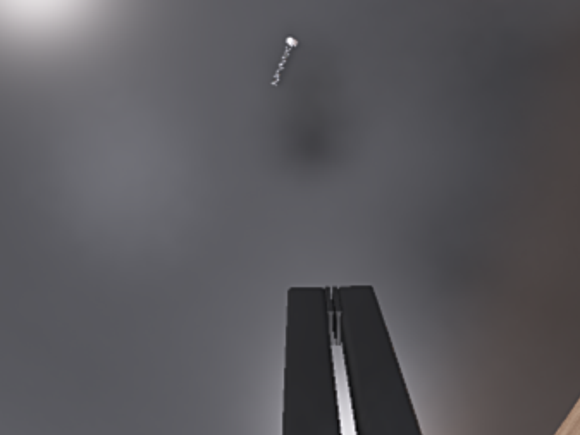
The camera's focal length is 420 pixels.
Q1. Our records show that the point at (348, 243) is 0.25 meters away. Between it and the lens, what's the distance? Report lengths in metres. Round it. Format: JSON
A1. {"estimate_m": 0.25}

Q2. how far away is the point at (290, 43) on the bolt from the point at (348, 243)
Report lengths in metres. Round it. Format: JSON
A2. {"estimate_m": 0.12}

